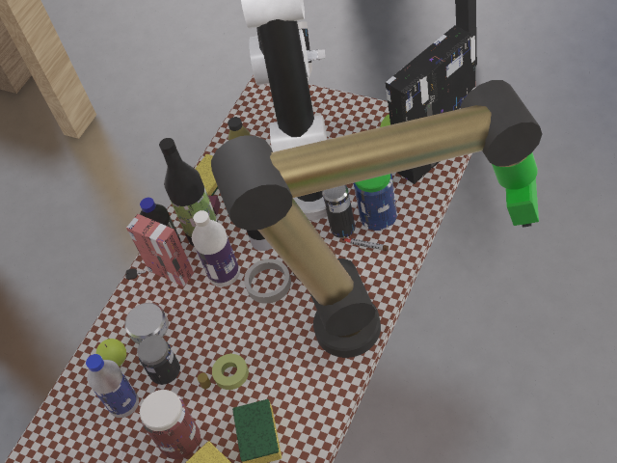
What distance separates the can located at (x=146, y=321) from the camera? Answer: 191 centimetres
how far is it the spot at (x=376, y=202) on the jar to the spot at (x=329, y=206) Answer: 10 centimetres
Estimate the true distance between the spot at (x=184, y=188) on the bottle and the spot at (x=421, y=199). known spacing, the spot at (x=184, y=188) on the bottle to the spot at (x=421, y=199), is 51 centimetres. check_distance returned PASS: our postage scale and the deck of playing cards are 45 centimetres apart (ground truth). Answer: 51 centimetres
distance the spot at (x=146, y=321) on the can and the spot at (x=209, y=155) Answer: 45 centimetres
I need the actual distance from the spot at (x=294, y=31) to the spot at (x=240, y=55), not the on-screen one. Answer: 171 centimetres
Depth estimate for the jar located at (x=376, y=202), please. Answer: 190 centimetres
